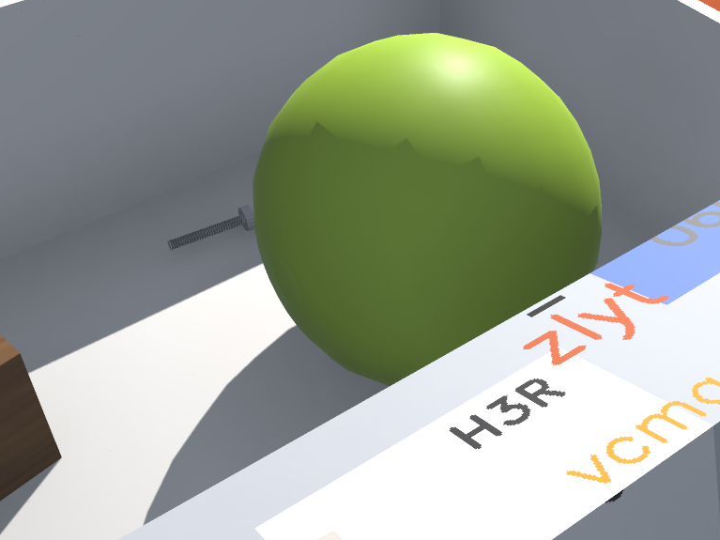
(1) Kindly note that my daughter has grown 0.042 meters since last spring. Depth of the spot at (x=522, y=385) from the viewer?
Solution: Roughly 0.139 meters
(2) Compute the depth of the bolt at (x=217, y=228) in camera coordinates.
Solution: Roughly 0.284 meters
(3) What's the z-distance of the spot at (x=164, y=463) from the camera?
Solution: Roughly 0.232 meters
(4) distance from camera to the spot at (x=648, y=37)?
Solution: Roughly 0.251 meters
